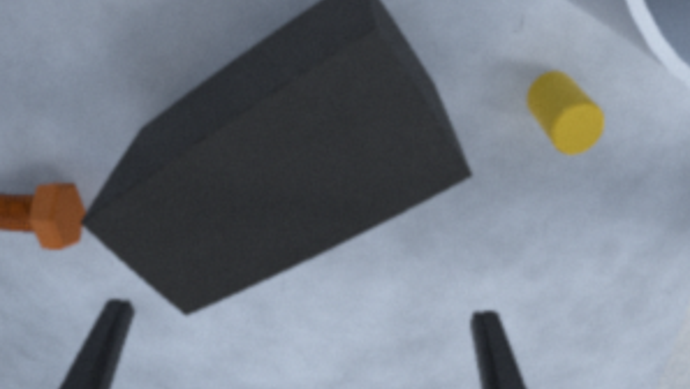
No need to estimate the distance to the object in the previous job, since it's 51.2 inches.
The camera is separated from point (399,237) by 9.6 inches.
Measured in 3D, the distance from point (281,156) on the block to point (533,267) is 7.2 inches.
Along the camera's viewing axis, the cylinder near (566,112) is 6.7 inches out.
